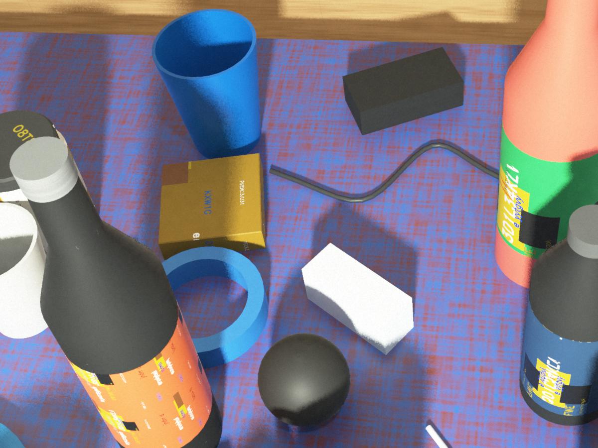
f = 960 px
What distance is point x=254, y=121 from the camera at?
About 86.4 cm
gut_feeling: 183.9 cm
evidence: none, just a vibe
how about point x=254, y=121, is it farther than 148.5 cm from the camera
No
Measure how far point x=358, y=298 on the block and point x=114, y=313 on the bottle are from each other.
About 23.3 cm
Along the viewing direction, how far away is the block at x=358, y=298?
About 72.3 cm
